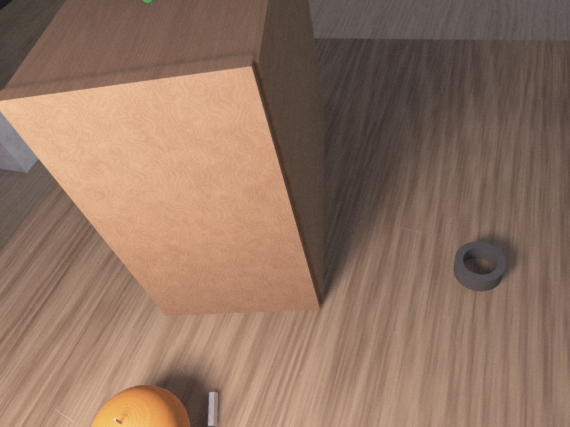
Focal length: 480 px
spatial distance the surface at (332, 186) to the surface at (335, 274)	13 cm
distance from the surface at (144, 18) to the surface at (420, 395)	38 cm
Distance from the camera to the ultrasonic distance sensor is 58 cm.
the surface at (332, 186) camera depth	60 cm
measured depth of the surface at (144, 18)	34 cm
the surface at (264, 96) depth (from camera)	30 cm
